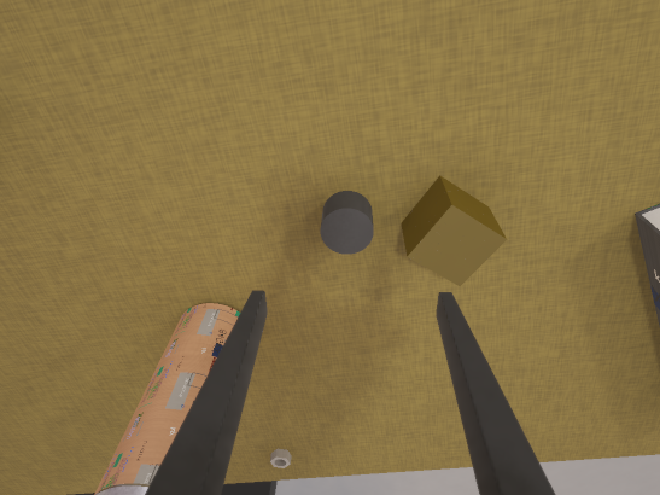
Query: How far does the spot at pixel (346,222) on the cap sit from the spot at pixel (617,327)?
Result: 212 mm.
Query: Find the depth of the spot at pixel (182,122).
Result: 238 mm.
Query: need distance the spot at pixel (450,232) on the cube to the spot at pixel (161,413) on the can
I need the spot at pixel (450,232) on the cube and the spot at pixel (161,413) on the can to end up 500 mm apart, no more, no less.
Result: 174 mm.
